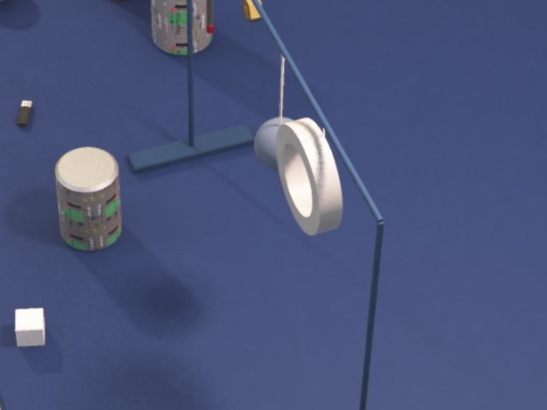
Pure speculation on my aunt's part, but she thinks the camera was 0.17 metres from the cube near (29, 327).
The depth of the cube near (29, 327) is 2.1 metres.
